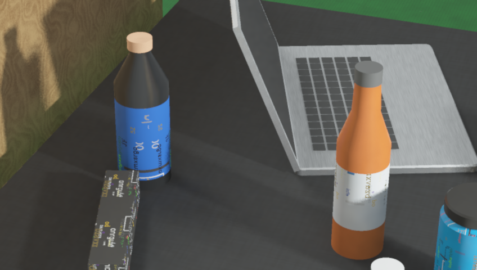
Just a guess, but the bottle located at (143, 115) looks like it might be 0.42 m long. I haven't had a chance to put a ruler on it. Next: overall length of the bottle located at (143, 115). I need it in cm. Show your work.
Distance: about 147.5 cm
Endpoints: (139, 32), (145, 189)
Size in pixels = sqrt((145 - 139)^2 + (189 - 32)^2) = 157 px
Focal length: about 1220 px
Physical size = distance * size in pixels / focal length = 147.5 * 157 / 1220 = 19.0 cm
